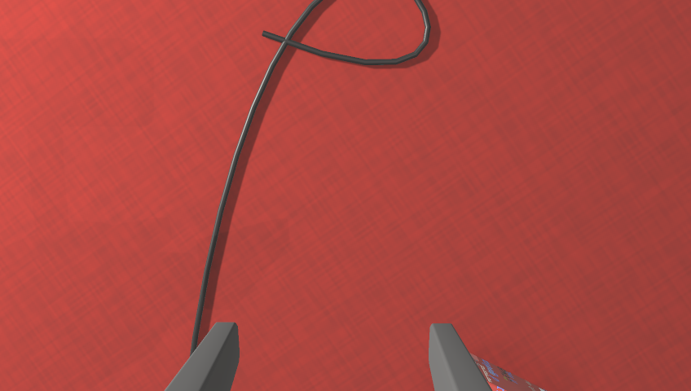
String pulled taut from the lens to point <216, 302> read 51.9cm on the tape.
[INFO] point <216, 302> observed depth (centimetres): 51.9
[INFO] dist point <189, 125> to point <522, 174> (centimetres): 32.5
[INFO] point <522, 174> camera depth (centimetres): 49.5
